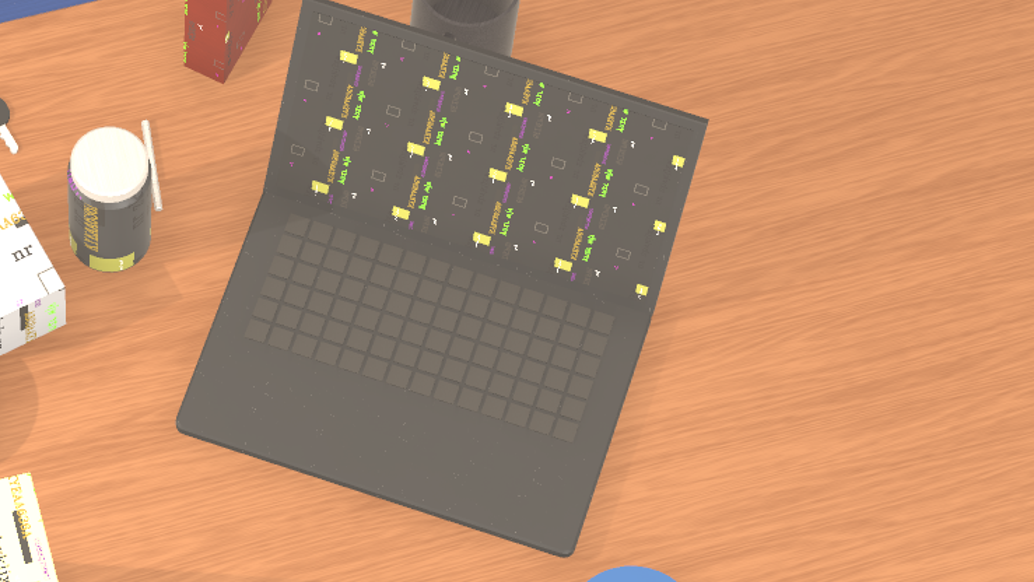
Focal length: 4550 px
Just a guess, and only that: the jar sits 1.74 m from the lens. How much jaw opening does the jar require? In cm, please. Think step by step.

Distance from the camera ~ 340.3 cm
Edges: (69, 199), (150, 199)
Apparent size = 150 - 69 = 81 px
True size = distance from the camera * apparent size / focal length = 340.3 * 81 / 4550 = 6.1 cm
